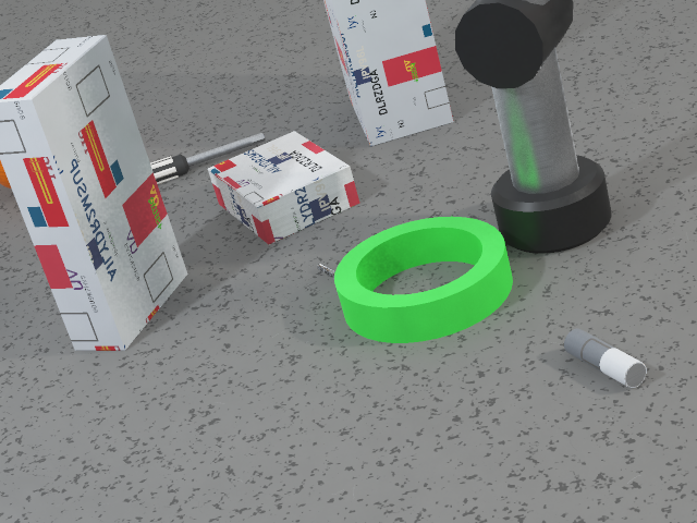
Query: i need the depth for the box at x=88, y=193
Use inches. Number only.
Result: 35.4
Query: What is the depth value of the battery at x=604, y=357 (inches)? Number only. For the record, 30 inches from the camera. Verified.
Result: 30
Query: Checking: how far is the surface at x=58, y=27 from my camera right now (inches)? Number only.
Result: 60.2
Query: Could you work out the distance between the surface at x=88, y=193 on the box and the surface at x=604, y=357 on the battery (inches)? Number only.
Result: 12.5
